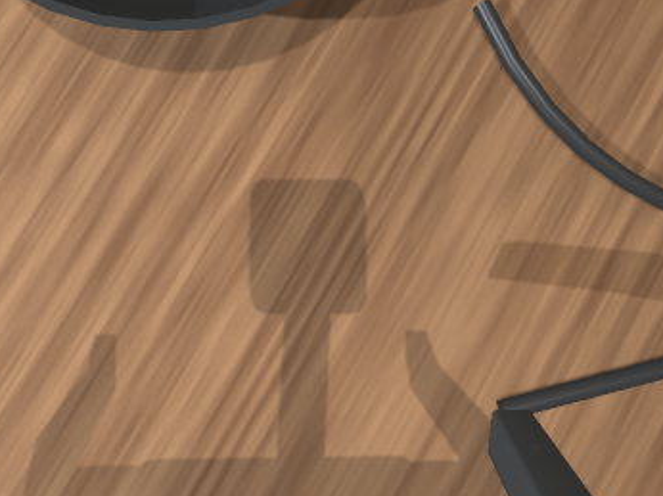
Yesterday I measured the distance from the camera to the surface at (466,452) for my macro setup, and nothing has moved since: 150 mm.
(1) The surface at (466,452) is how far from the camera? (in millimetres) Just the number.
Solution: 150
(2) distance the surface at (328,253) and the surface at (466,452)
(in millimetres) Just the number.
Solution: 57
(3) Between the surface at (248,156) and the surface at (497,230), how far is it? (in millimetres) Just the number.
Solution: 64
